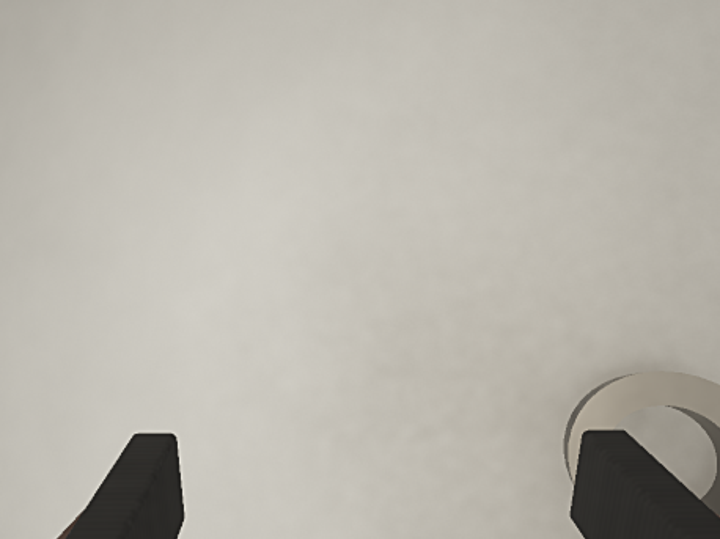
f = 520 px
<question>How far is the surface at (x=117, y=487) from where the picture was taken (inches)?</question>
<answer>About 2.8 inches.</answer>
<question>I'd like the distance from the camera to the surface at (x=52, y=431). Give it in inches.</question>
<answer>About 9.2 inches.</answer>
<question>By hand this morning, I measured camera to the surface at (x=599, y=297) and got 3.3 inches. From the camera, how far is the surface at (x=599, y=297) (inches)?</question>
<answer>3.3 inches.</answer>
